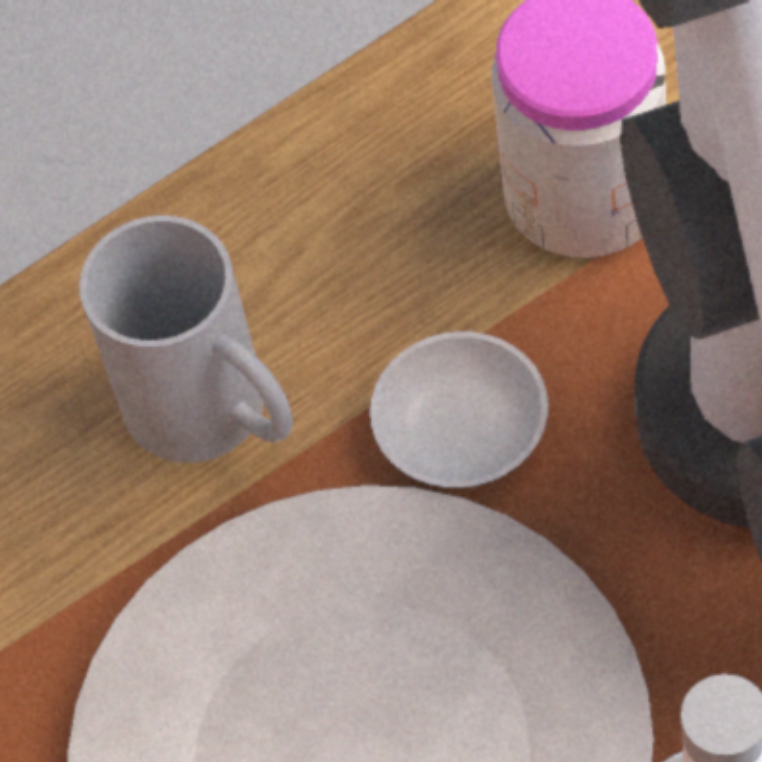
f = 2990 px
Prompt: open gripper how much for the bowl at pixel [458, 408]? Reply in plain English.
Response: Width-wise, the bowl at pixel [458, 408] comes in at 0.08 m.

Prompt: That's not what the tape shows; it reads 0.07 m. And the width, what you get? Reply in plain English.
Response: The span of the bowl at pixel [458, 408] from edge to edge is 0.07 m.

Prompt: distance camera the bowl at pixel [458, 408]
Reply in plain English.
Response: Measured from the camera, the bowl at pixel [458, 408] is 1.21 m away.

